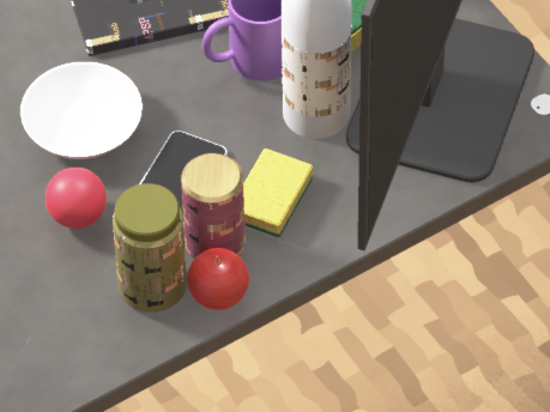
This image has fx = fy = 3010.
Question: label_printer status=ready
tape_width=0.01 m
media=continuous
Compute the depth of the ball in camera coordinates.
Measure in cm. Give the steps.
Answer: Actual size ≈ 6.5 cm
Opposite edges: (46, 198), (106, 198)
Apparent size = 106 - 46 = 60 px
Distance from the camera = focal length × actual size / apparent size = 3010 × 6.5 / 60 = 326.1 cm
